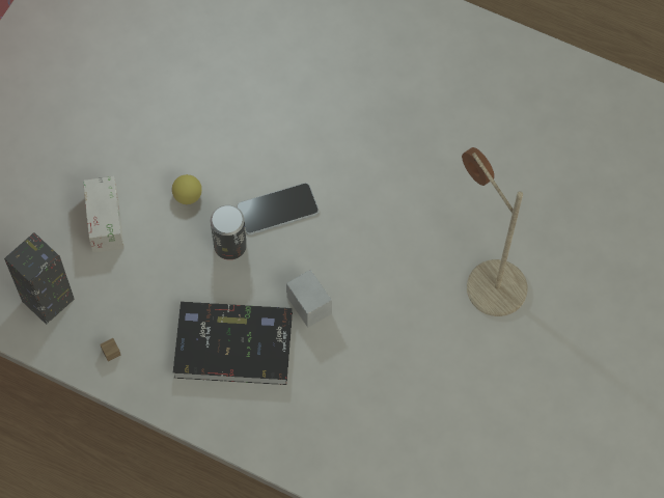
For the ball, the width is 0.06 m.
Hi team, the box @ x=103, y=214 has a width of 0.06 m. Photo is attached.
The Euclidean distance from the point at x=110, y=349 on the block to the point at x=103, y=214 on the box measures 0.26 m.
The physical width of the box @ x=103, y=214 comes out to 0.06 m.
